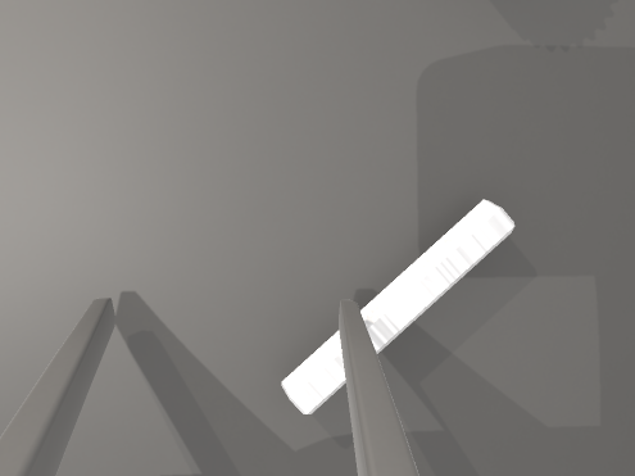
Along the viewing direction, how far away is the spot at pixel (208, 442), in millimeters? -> 102mm from the camera.
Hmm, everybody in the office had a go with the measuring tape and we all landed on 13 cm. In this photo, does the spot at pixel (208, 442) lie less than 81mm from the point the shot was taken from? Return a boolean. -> false
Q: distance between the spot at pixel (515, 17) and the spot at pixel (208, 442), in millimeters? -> It comes to 134mm.
